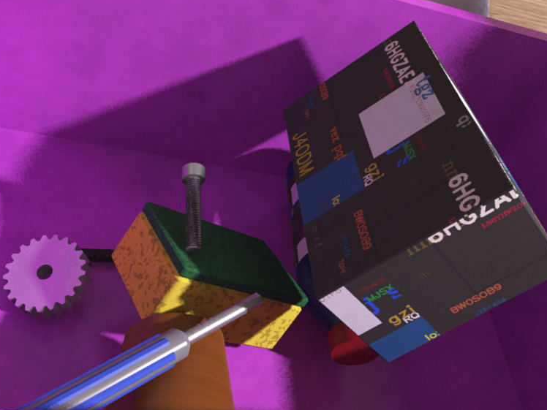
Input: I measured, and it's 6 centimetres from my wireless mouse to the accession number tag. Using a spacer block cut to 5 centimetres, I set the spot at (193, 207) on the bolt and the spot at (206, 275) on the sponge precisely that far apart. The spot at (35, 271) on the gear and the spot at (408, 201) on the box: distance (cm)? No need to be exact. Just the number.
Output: 29
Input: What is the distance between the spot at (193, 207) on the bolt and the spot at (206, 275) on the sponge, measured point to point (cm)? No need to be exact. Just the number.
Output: 5
